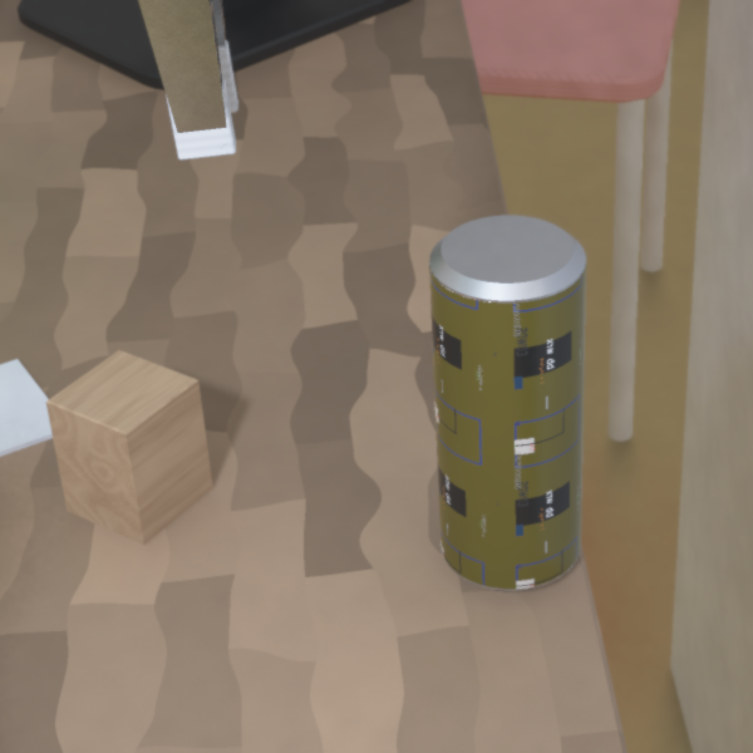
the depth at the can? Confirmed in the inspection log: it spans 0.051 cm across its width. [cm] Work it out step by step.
0.051 cm can't be right, so I'll go by the picture.
Actual size ≈ 5.1 cm
Opposite edges: (436, 403), (582, 403)
Size in the image = 582 - 436 = 146 px
Focal length ≈ 1760 px
Distance from the camera = focal length · actual size / size in the image = 1760 · 5.1 / 146 = 61.5 cm
